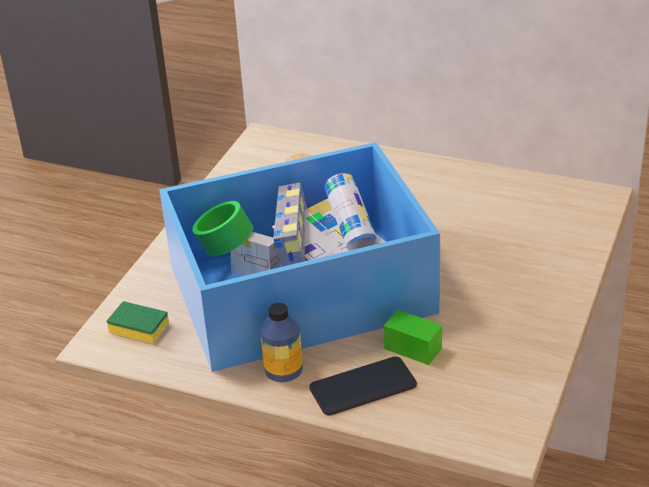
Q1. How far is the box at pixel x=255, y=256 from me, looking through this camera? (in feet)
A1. About 7 ft.

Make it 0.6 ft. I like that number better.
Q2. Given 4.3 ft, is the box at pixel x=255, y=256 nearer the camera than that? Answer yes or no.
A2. No.

